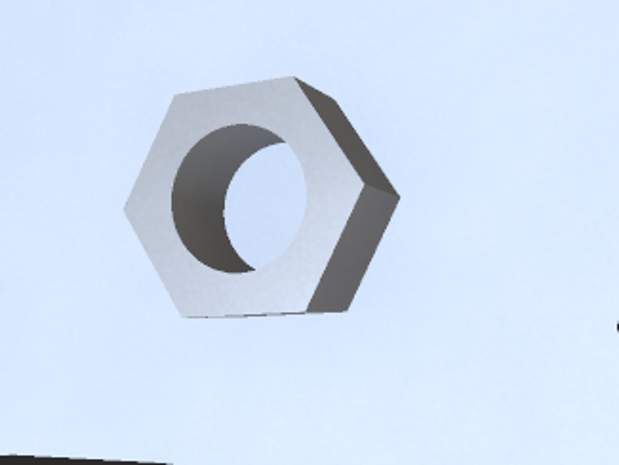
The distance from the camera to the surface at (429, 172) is 6 inches.
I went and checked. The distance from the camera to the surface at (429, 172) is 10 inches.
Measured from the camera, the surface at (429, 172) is 10 inches away.
